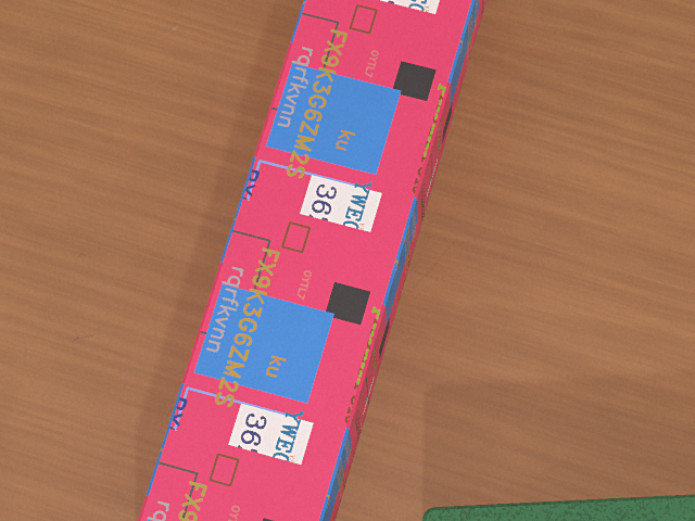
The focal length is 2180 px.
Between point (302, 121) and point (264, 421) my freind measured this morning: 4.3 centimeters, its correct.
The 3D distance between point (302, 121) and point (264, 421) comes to 4.3 centimeters.
